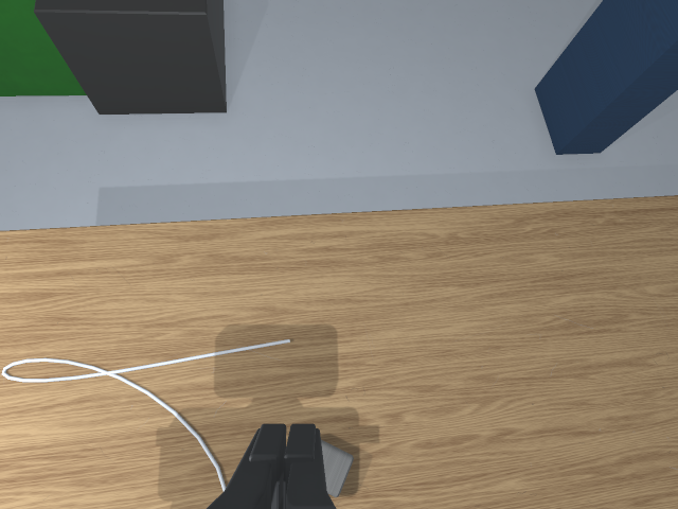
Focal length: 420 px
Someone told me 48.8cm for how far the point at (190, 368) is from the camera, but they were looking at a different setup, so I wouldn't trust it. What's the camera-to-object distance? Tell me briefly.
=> 41.1cm.
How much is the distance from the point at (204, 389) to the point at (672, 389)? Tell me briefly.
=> Roughly 50cm in a straight line.
